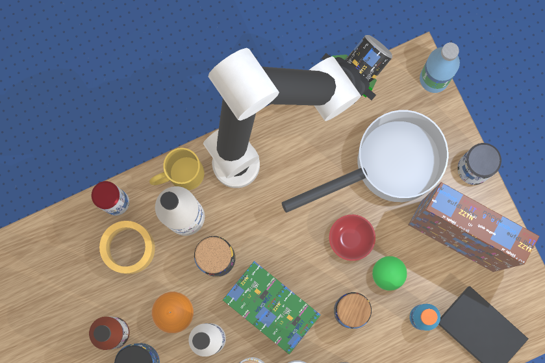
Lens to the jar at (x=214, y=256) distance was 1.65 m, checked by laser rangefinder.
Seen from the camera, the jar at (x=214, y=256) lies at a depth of 1.65 m.
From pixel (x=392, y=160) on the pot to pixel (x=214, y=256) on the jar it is 0.32 m.
